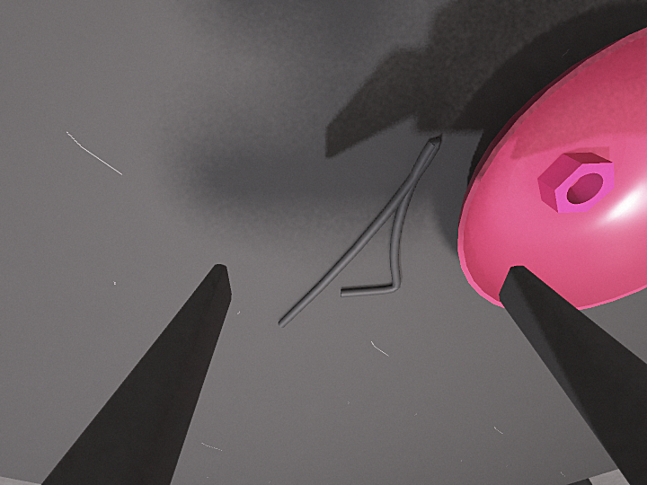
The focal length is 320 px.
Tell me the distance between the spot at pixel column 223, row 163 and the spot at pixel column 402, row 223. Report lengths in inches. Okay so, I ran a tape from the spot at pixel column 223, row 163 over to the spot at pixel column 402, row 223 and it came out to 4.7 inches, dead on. 4.7 inches
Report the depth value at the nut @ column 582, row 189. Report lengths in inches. Approx. 7.8 inches
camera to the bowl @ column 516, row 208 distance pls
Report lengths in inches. Approx. 8.4 inches
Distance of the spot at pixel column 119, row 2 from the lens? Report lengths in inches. Approx. 5.5 inches
